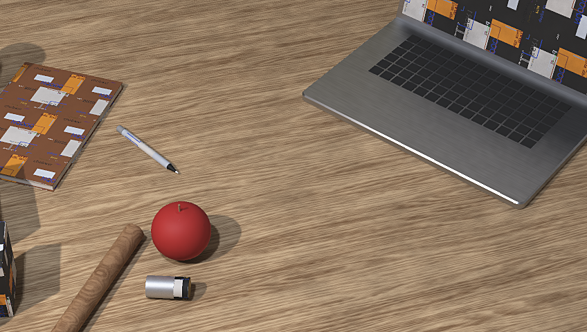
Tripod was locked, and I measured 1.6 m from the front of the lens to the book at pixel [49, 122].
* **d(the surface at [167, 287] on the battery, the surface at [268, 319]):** 0.12 m
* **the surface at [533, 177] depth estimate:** 1.53 m
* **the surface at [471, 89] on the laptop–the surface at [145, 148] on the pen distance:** 0.46 m
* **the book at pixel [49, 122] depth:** 1.6 m
